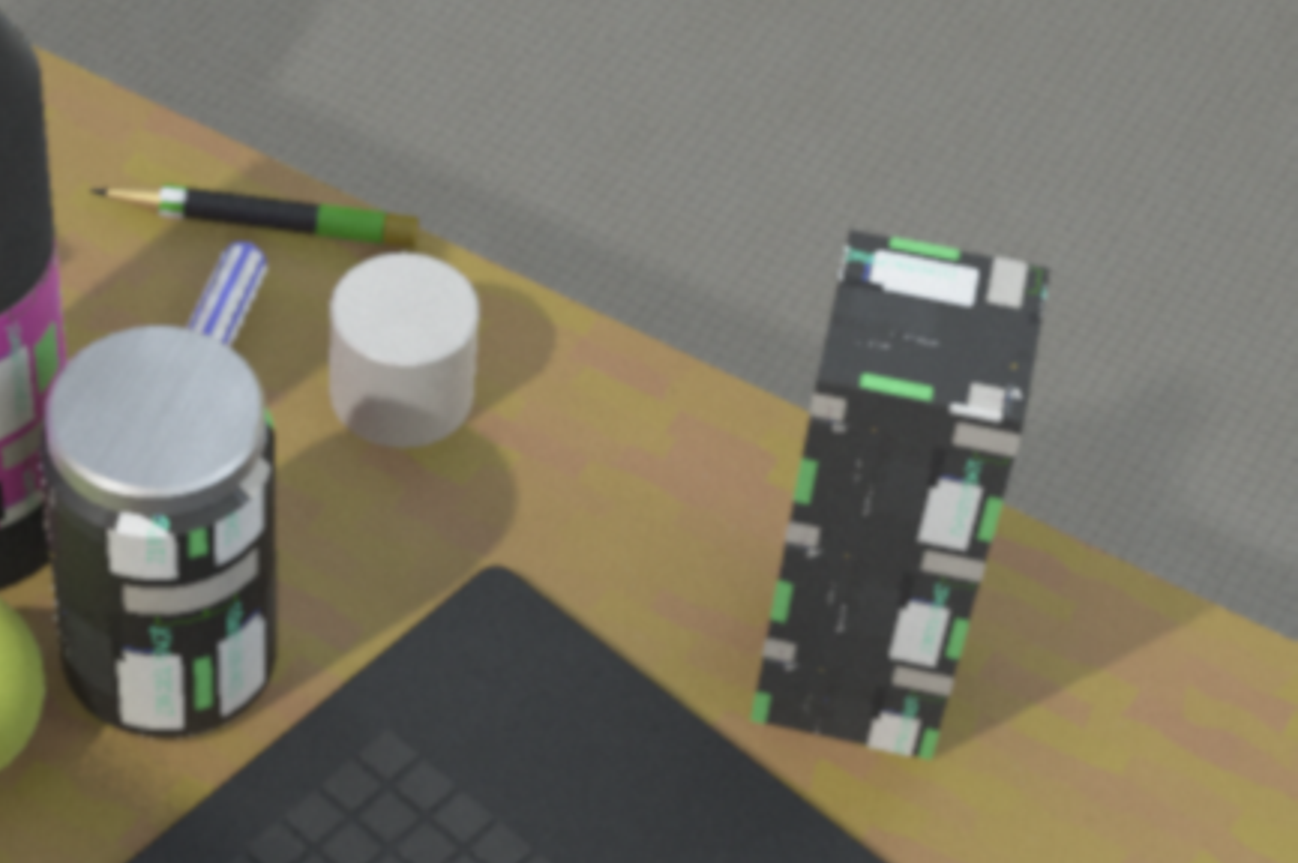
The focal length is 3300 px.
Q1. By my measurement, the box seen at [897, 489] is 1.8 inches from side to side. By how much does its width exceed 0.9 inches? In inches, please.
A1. 0.9 inches.

